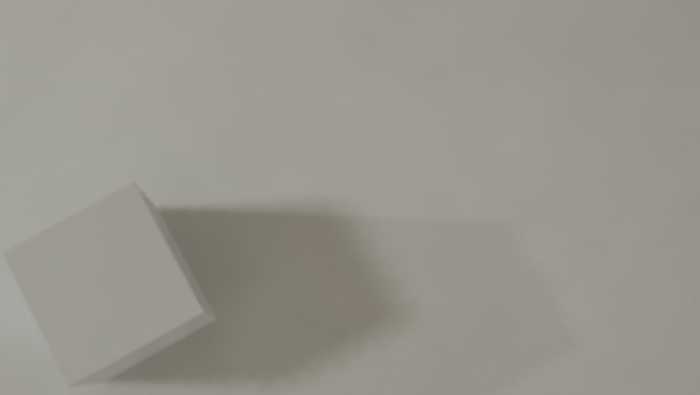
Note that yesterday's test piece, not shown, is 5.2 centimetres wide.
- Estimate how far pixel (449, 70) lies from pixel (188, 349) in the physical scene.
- 7.8 centimetres
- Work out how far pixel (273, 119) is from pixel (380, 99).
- 2.2 centimetres
